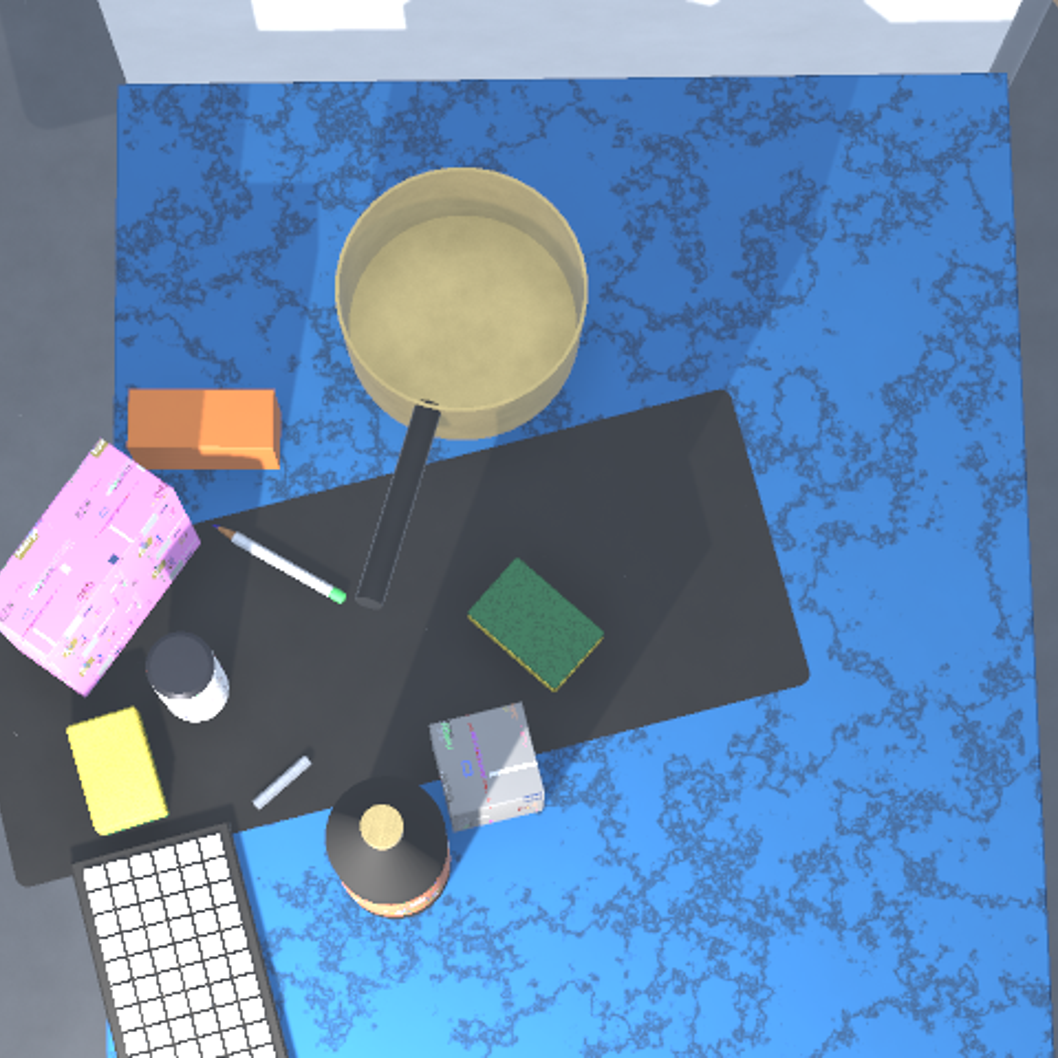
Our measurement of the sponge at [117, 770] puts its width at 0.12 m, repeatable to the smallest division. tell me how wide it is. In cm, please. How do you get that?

Physical span ≈ 12.0 cm (as stated)
No estimate is needed, so the answer is 12.0 cm.
